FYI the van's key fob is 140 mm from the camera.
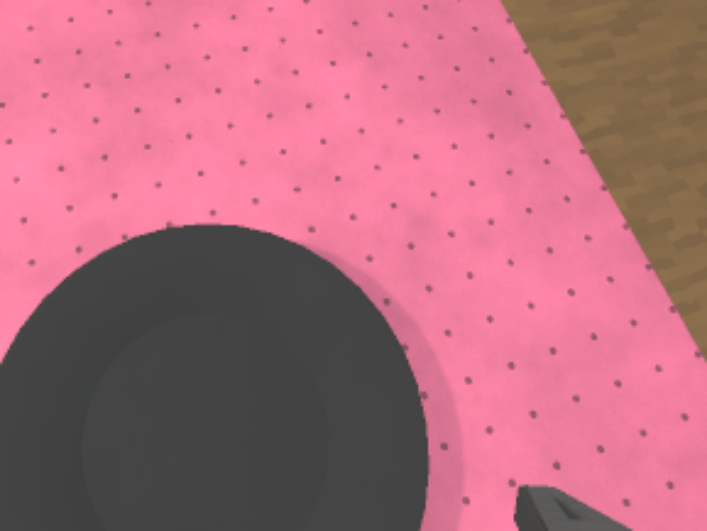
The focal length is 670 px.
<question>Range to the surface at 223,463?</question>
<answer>The camera is 332 mm from the surface at 223,463.</answer>
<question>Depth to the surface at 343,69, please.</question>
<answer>412 mm from the camera.</answer>
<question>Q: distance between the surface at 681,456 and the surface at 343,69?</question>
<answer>Around 274 mm.</answer>
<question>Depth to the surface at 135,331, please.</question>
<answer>It's about 338 mm away.</answer>
